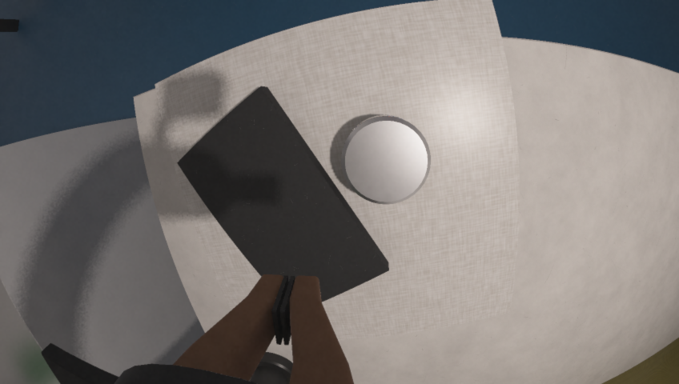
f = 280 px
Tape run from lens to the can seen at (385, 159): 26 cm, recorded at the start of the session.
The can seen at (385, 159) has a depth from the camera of 26 cm.
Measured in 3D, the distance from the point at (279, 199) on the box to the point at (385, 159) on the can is 12.1 cm.
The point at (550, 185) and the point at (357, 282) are 26.8 cm apart.
